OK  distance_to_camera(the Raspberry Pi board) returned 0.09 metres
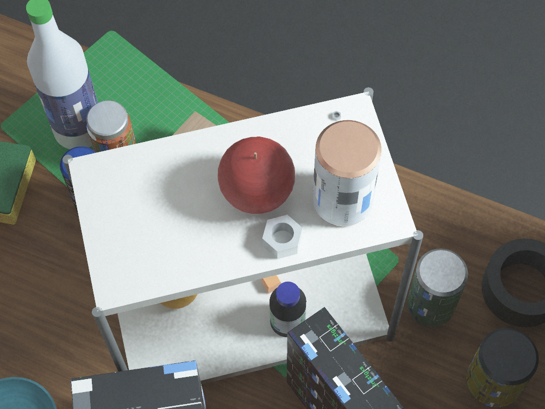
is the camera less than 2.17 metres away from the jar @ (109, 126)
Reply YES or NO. YES.
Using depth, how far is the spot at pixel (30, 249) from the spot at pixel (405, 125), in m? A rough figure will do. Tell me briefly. Straight line: 1.04 metres.
